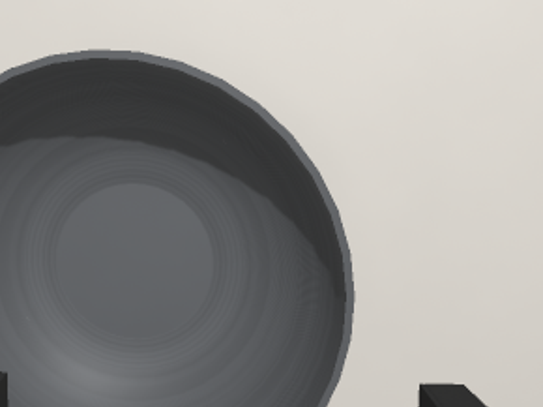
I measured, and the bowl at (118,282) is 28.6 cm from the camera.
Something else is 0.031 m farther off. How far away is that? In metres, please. 0.317
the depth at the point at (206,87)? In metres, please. 0.23
